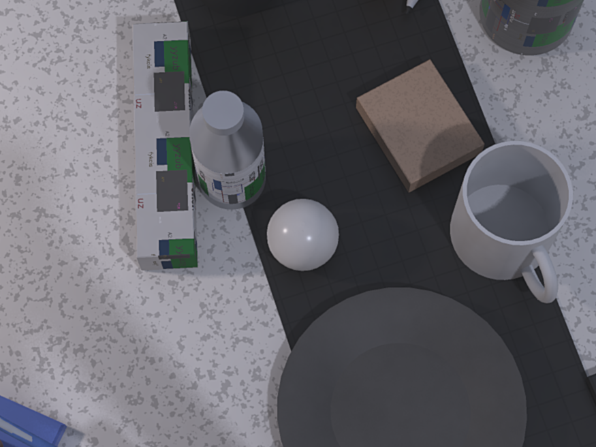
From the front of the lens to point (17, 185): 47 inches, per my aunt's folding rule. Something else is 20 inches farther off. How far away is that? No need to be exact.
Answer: 67 inches
